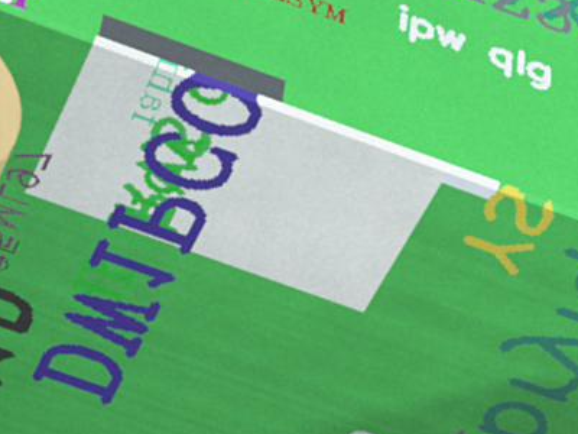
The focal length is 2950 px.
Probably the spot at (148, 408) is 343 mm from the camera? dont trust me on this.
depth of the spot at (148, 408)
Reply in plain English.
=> The depth is 420 mm.
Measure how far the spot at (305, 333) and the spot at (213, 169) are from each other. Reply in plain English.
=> That's roughly 32 mm.
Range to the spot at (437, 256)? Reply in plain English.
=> Roughly 395 mm from the viewpoint.
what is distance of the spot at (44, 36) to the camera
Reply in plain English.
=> Roughly 375 mm from the viewpoint.
